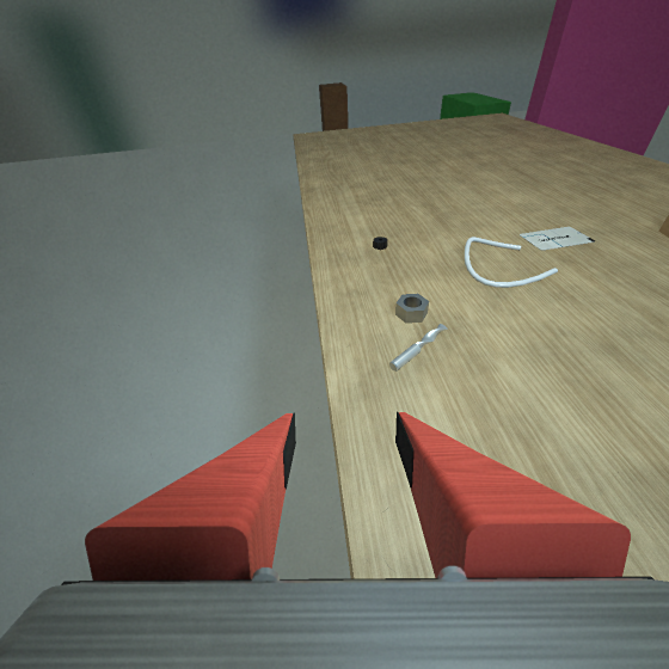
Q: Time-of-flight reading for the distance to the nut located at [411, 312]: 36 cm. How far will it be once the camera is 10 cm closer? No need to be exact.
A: 26 cm.
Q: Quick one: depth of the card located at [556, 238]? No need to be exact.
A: ~49 cm.
